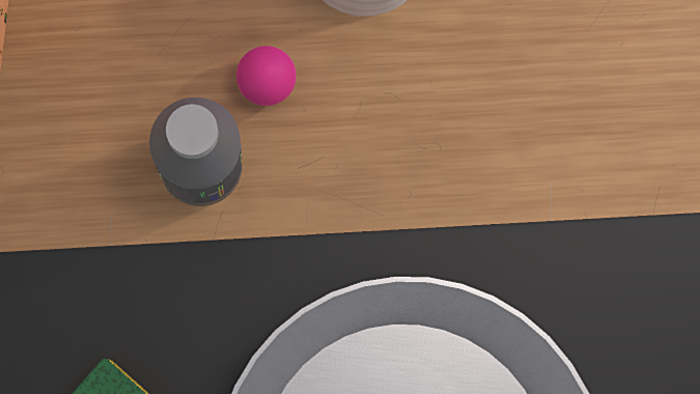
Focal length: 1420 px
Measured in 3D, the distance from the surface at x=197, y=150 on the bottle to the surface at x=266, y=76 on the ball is 112 mm.
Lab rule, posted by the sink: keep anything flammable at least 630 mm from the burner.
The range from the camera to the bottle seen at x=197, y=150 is 820 mm.
